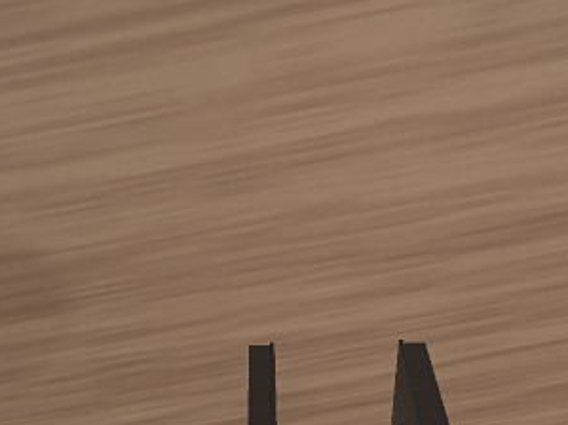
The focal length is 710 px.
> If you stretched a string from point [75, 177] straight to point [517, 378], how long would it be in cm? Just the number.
18.8
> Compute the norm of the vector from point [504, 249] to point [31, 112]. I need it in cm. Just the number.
16.4
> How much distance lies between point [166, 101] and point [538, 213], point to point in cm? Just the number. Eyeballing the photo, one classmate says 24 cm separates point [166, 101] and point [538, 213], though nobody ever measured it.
13.1
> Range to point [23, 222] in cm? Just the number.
22.7
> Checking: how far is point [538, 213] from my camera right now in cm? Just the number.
24.6
